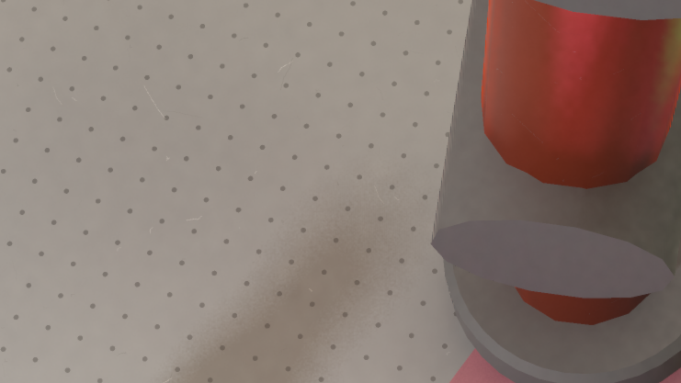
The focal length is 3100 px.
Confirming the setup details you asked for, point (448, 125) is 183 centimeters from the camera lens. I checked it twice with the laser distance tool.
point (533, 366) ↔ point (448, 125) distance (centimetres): 18
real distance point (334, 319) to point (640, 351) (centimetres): 19
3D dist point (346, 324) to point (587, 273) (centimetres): 26
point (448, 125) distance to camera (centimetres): 183
